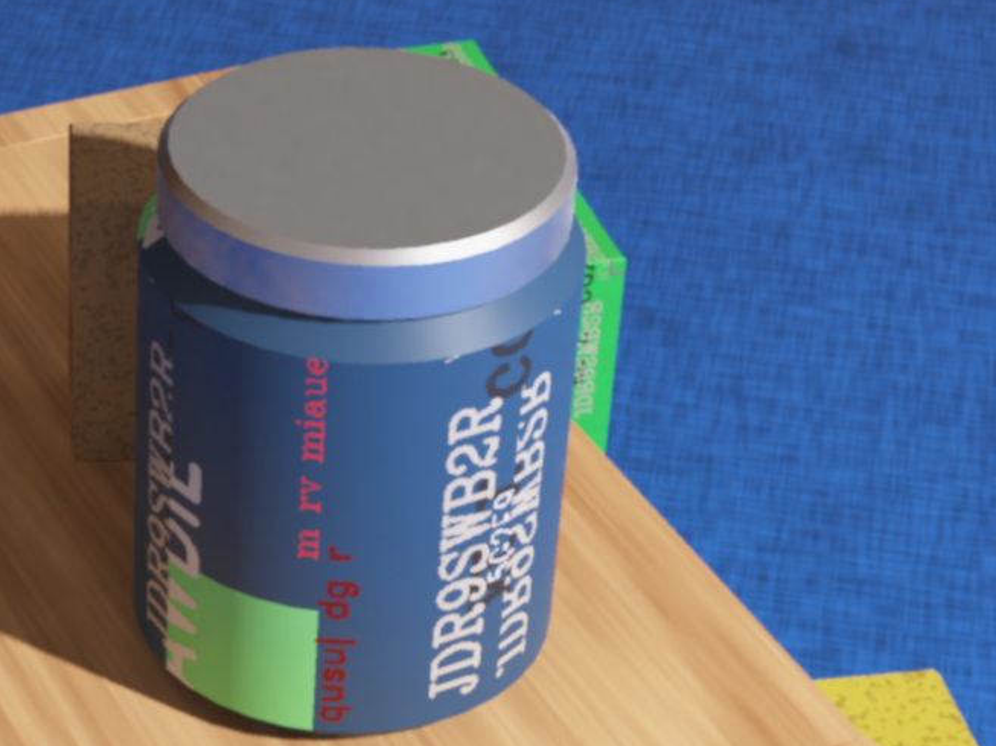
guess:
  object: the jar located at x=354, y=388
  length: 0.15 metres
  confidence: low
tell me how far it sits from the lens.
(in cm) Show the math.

True span ≈ 12.8 cm
Edge pixels: (354, 736), (364, 48)
Span in the image = sqrt((364 - 354)^2 + (736 - 48)^2) = 688 px
Focal length ≈ 3530 px
Depth = focal length * true span / span in the image = 3530 * 12.8 / 688 = 65.7 cm
